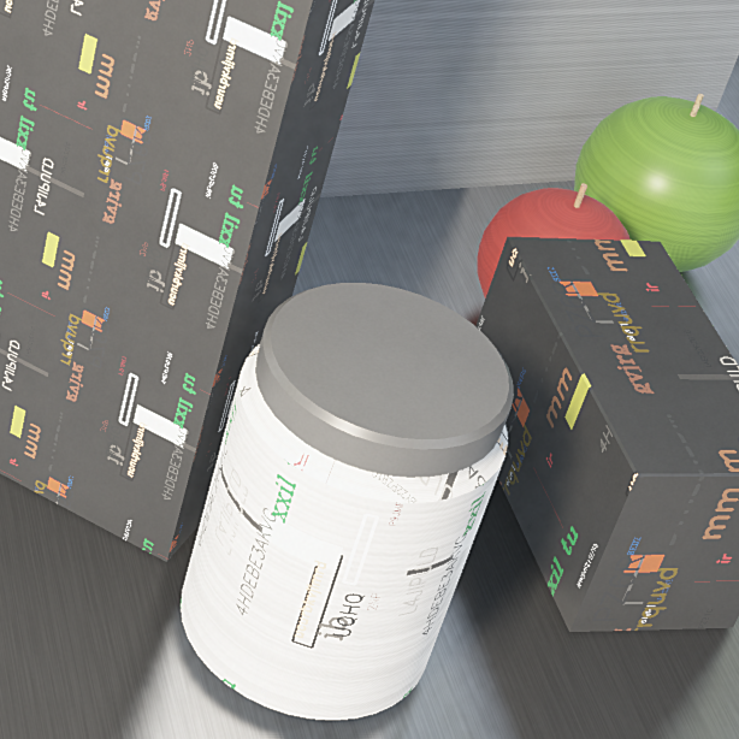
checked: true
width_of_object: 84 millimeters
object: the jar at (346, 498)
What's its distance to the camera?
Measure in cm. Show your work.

Actual size ~ 8.4 cm (your figure)
Opposite edges: (218, 459), (471, 543)
Size in pixels = sqrt((471 - 218)**2 + (543 - 459)**2) = 267 px
Focal length ~ 2120 px
Distance = focal length * actual size / size in pixels = 2120 * 8.4 / 267 = 66.7 cm
